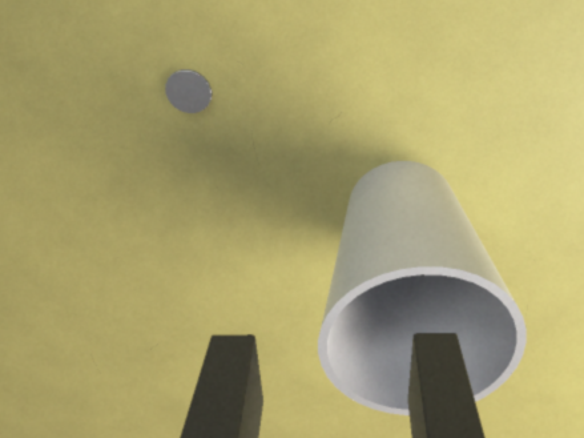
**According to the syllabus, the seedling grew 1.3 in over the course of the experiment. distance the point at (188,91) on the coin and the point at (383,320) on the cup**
4.8 in.

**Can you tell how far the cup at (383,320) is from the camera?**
9.3 in.

